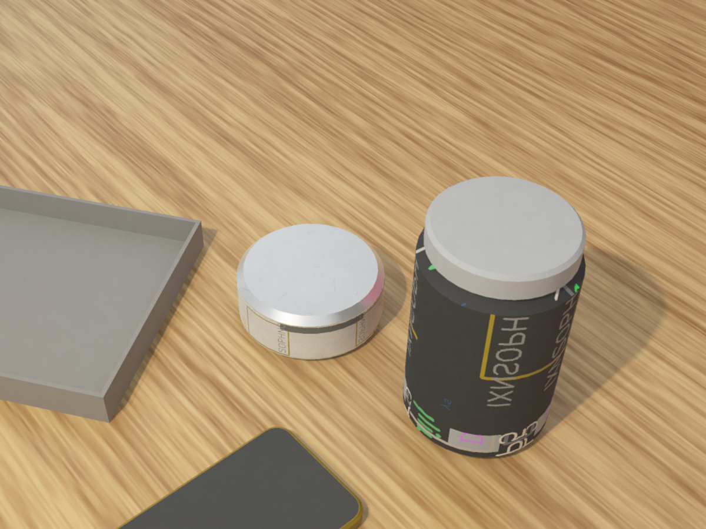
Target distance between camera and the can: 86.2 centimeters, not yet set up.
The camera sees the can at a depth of 53.2 centimeters.
